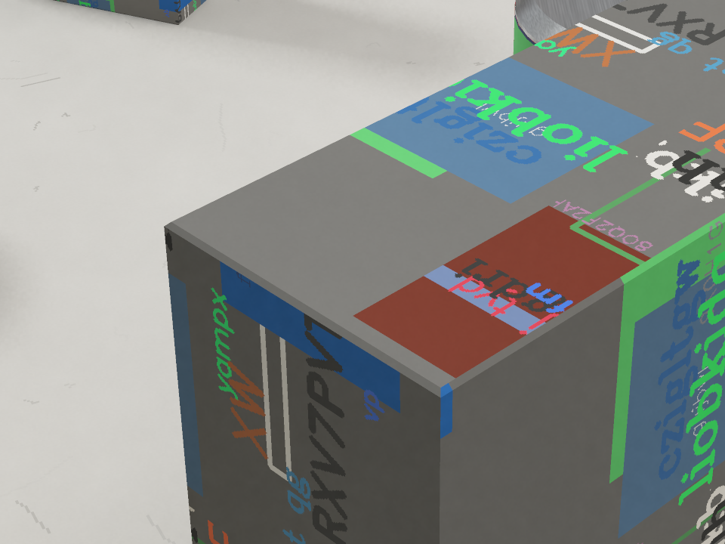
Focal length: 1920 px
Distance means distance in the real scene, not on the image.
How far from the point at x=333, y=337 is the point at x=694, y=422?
7.1 cm
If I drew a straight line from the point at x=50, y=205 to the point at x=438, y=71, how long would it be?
14.9 cm
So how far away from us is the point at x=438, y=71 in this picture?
66.7 cm
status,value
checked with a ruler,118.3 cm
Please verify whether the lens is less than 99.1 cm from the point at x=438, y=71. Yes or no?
no
